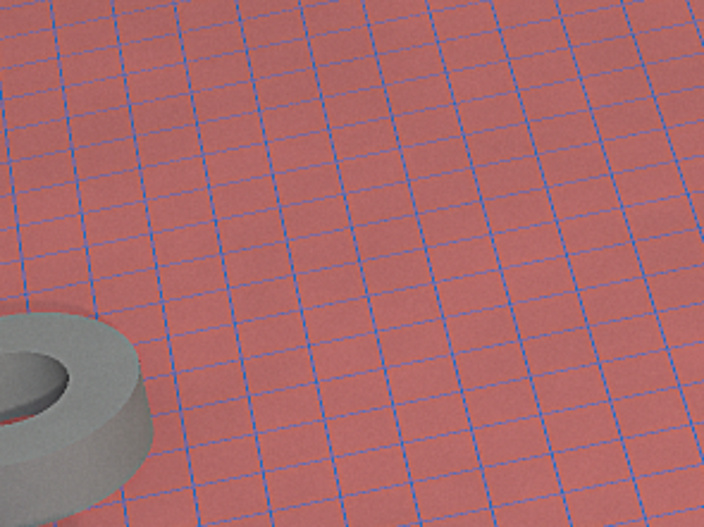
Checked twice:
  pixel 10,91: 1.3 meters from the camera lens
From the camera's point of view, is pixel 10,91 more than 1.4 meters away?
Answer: No
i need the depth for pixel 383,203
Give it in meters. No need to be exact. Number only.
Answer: 1.2
